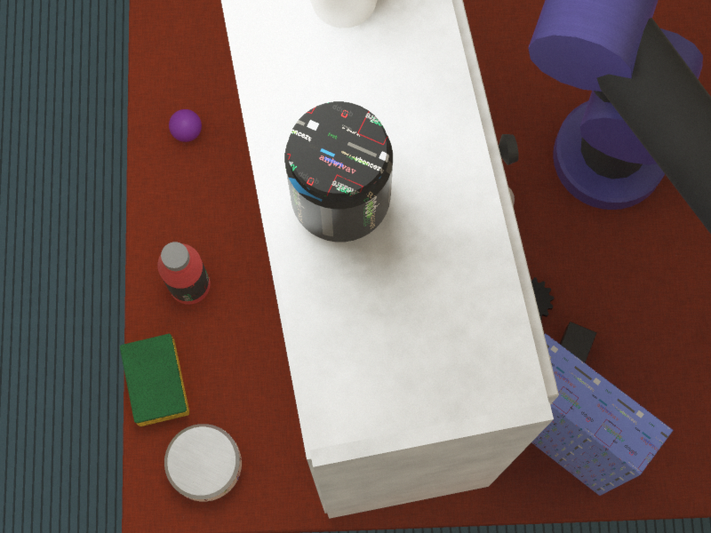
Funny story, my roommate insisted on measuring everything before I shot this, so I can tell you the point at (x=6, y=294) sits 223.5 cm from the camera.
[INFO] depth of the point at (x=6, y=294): 223.5 cm
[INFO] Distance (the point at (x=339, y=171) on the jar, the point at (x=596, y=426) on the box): 44.4 cm
